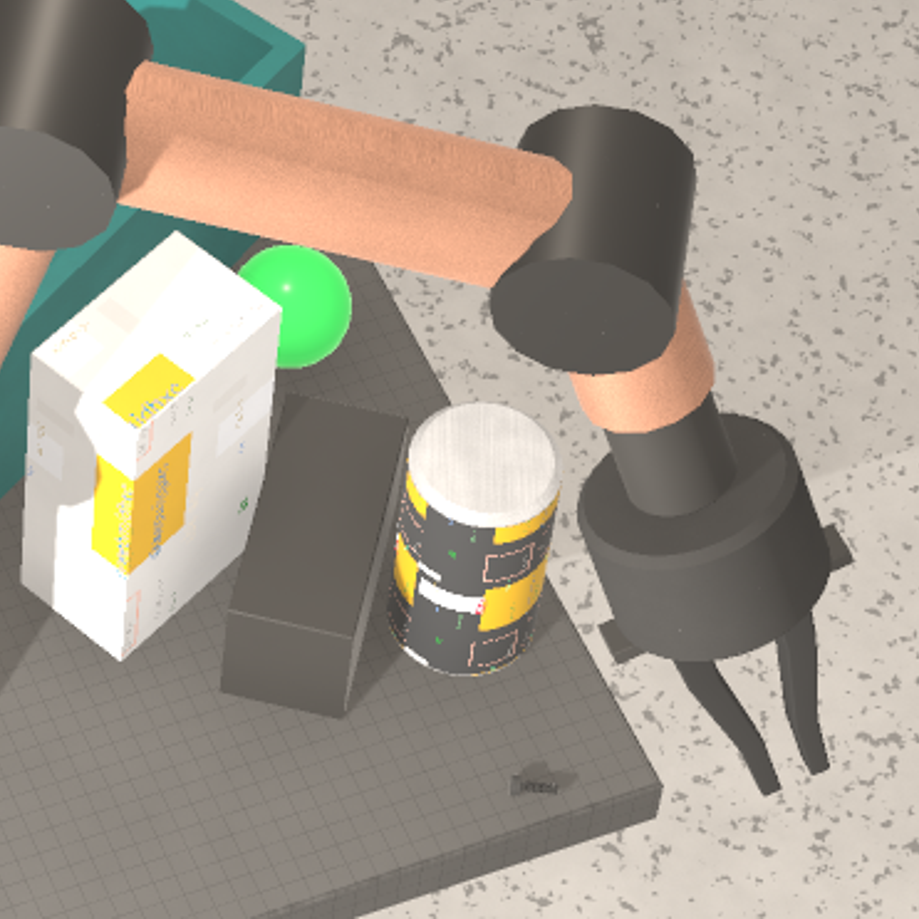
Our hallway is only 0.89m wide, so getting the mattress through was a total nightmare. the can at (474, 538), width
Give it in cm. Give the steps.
Depth ≈ 214.1 cm
Edge pixels: (397, 527), (549, 549)
Size in pixels = √((549 − 397)² + (549 − 527)²) = 154 px
Focal length ≈ 5000 px
Real size = depth × size in pixels / focal length = 214.1 × 154 / 5000 = 6.6 cm
